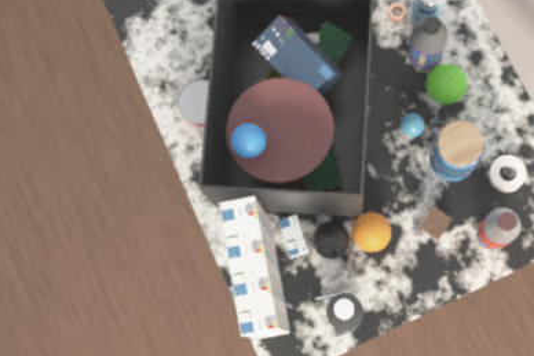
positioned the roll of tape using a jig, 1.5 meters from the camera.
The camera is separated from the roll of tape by 1.5 meters.
